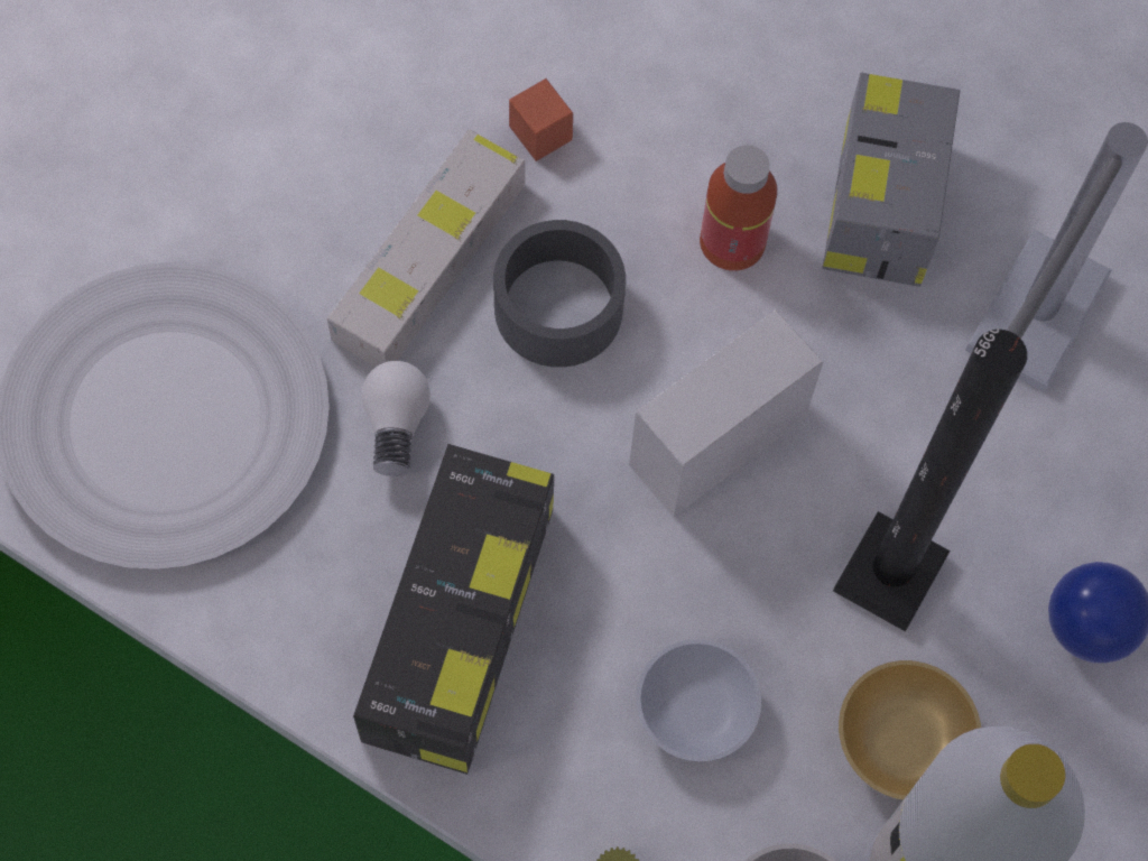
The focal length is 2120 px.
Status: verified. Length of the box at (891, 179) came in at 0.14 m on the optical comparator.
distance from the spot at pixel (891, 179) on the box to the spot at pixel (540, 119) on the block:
0.25 m
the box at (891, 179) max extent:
0.14 m
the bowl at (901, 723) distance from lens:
1.4 m
